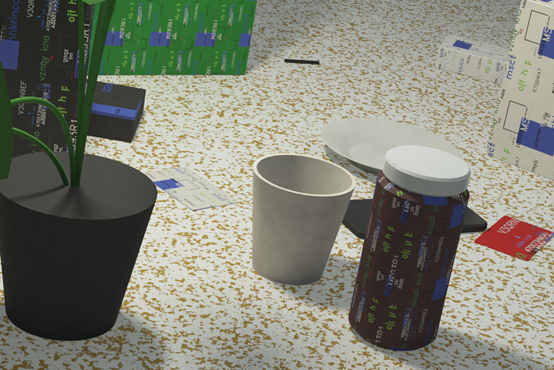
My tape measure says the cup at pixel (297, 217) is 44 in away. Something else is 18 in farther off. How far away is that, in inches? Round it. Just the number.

62

